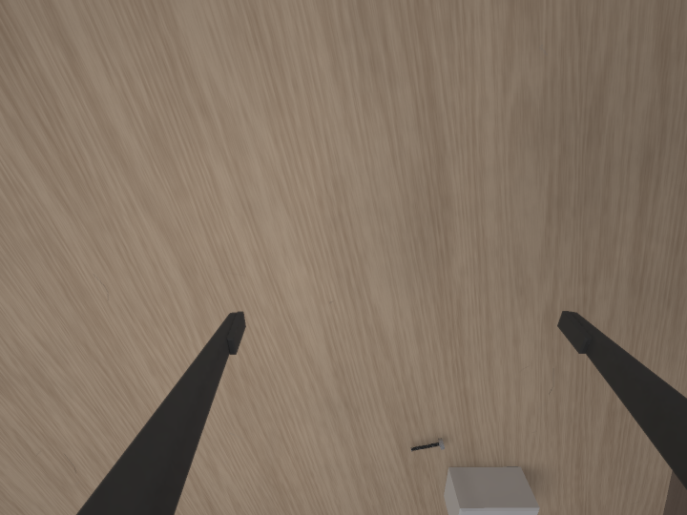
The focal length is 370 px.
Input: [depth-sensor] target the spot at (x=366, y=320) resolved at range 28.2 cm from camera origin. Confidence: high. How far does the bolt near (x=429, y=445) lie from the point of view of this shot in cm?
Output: Relative to the camera, the bolt near (x=429, y=445) sits at a depth of 33.1 cm.
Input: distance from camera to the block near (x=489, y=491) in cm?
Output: The range from the camera to the block near (x=489, y=491) is 32.8 cm.
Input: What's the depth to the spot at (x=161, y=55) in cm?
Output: The range from the camera to the spot at (x=161, y=55) is 20.8 cm.
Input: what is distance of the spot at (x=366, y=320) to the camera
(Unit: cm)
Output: The spot at (x=366, y=320) has a depth from the camera of 28.2 cm.
